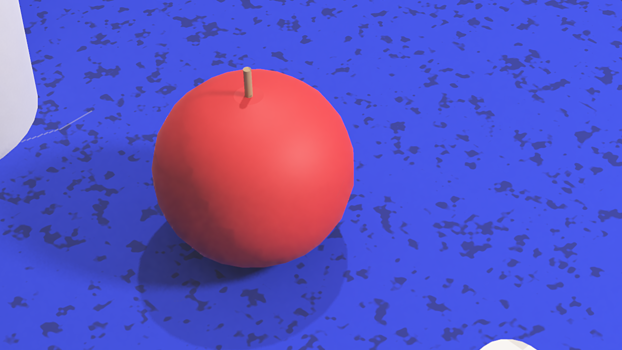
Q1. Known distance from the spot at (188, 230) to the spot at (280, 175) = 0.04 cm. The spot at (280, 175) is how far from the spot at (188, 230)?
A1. About 0.04 m, going by the photo. Is 0.04 cm a typo?

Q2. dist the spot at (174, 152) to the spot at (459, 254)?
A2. Estimated: 0.1 m.

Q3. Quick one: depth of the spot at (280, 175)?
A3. 0.4 m from the camera.

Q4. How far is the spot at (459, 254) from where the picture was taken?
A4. I'd estimate 0.44 m.

